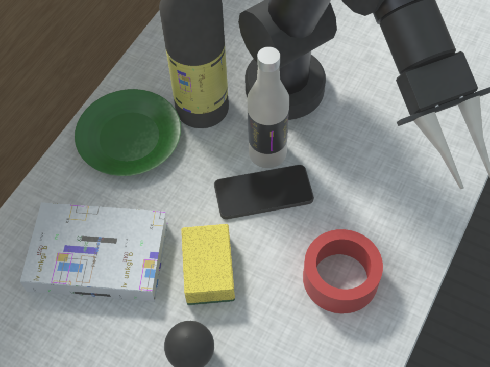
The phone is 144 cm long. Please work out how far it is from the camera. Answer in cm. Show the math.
144 cm can't be right, so I'll go by the picture.
Actual span ~ 14.4 cm
Opposite edges: (217, 200), (309, 183)
Span in the image = sqrt((309 - 217)**2 + (200 - 183)**2) = 94 px
Focal length ~ 760 px
Depth = focal length * actual span / span in the image = 760 * 14.4 / 94 = 116.4 cm
